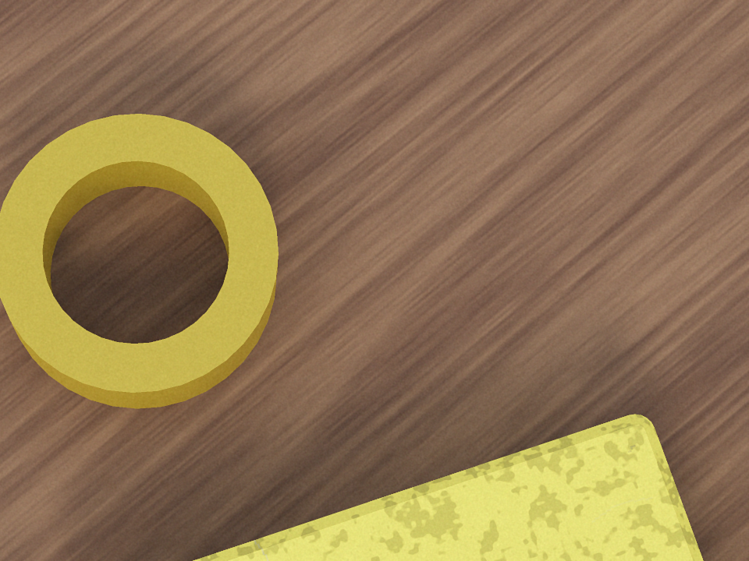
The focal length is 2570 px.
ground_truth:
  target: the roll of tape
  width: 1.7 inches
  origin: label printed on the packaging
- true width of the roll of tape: 1.7 inches.
